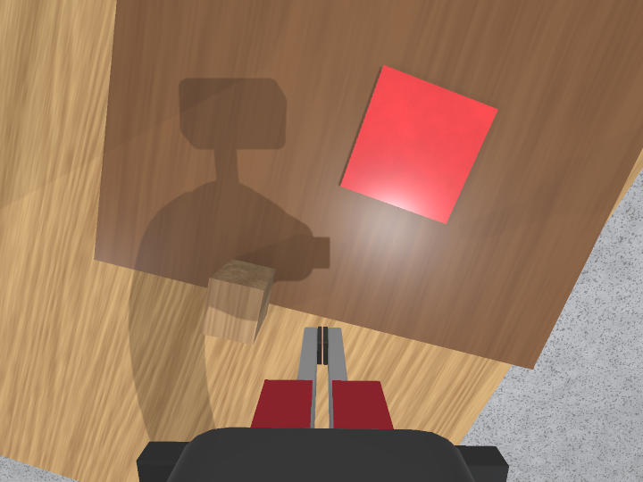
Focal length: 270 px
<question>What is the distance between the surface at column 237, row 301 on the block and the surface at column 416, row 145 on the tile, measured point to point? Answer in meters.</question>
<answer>0.164 m</answer>
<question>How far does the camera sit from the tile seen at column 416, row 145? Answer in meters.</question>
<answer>0.193 m</answer>
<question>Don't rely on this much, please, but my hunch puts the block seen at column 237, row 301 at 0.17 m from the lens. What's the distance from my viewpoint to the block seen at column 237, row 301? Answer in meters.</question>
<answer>0.179 m</answer>
